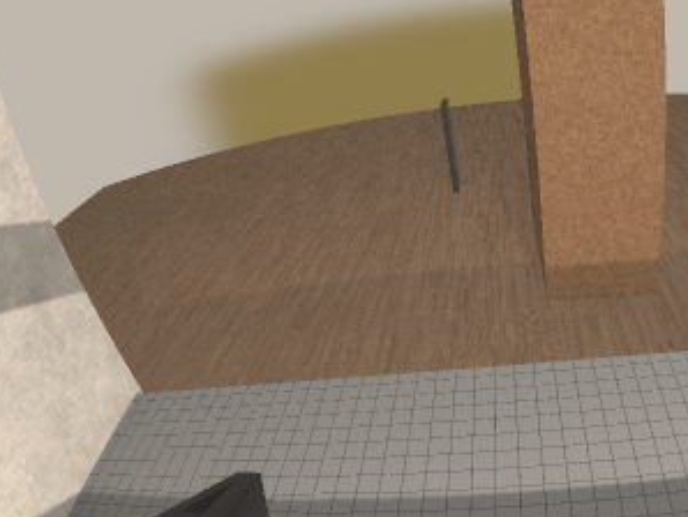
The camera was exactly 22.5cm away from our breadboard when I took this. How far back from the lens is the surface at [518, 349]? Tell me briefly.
153.4cm from the camera.
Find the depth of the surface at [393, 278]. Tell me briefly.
Looks like 210.7cm.
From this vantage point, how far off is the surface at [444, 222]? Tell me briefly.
Maybe 244.2cm.
